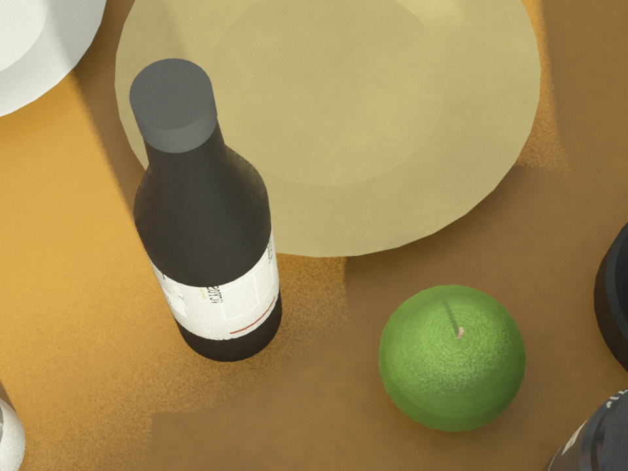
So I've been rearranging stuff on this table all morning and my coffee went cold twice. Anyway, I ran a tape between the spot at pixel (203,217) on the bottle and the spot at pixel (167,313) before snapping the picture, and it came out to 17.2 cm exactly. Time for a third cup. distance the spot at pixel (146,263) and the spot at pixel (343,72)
17.1 cm

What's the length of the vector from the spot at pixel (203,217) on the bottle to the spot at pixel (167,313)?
17.2 cm

